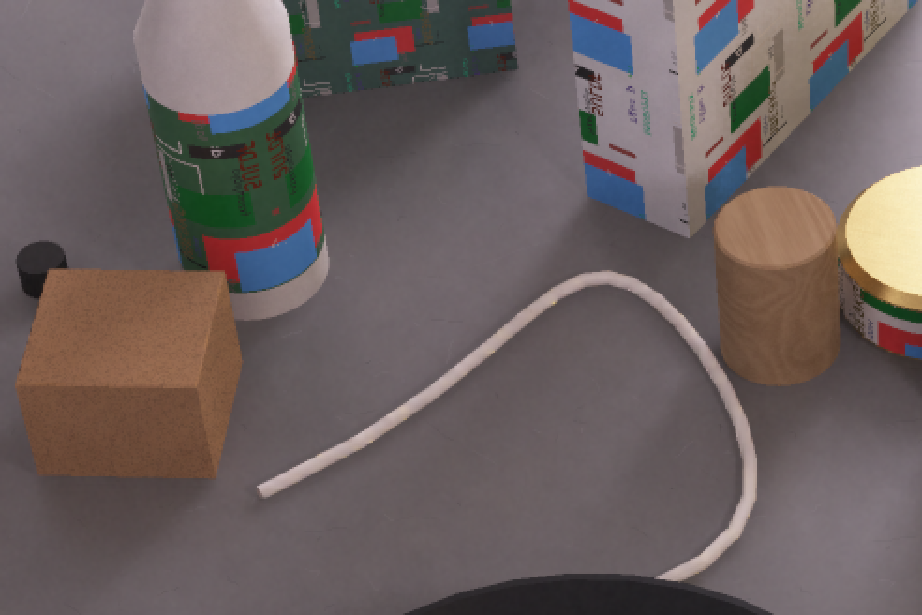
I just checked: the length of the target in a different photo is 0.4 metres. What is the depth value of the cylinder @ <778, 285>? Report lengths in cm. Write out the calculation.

Actual size ≈ 7.7 cm
Opposite edges: (774, 186), (780, 385)
Size in pixels = √((780 − 774)² + (385 − 186)²) = 199 px
Focal length ≈ 3660 px
Depth = focal length × actual size ÷ size in pixels = 3660 × 7.7 ÷ 199 = 141.6 cm
